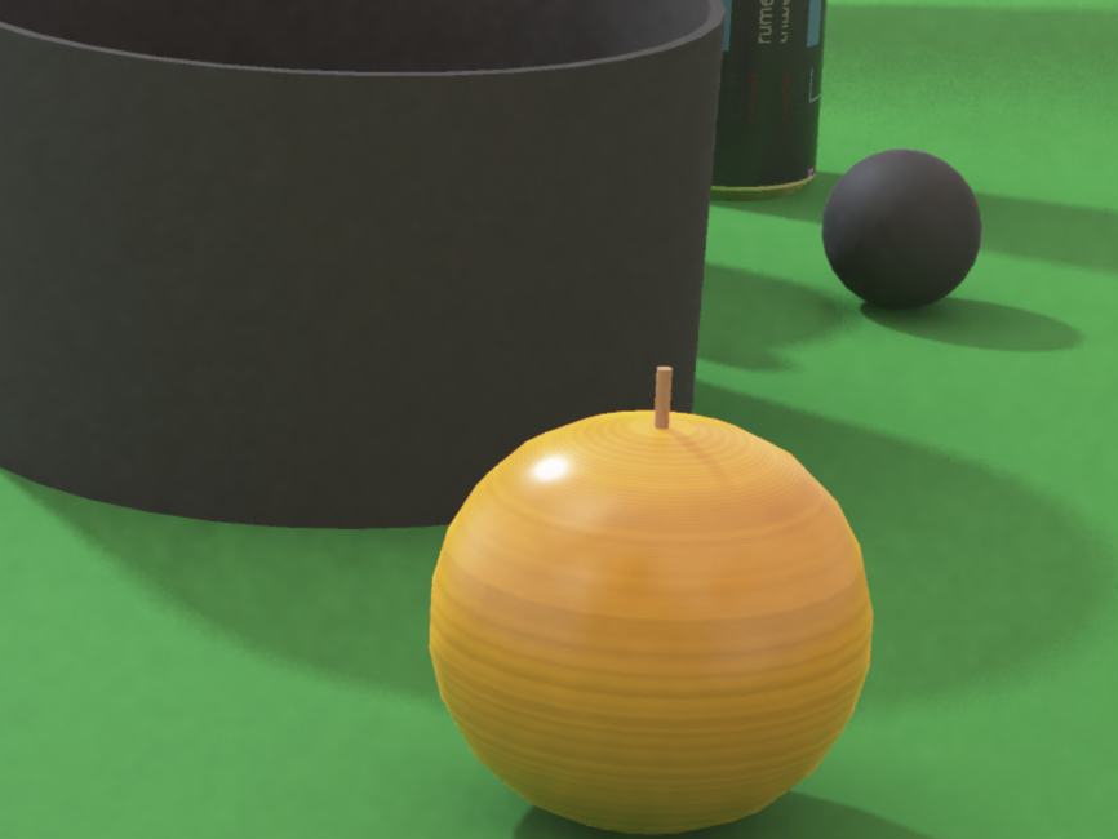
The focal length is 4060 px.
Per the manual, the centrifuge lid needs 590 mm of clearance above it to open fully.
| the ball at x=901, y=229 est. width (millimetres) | 40 |
